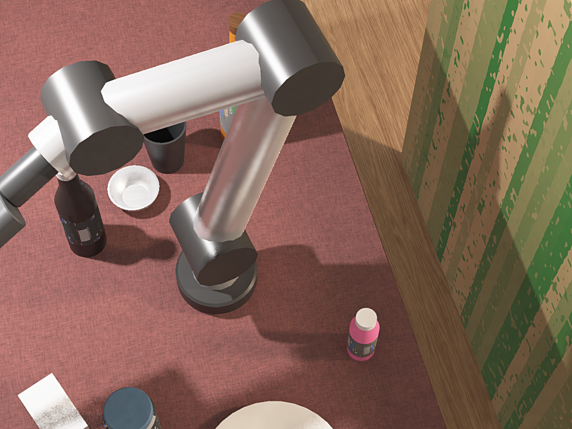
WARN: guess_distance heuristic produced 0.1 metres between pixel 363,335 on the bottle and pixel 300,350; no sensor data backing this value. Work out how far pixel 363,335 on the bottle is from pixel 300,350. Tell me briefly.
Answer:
Around 0.13 metres, point to point.
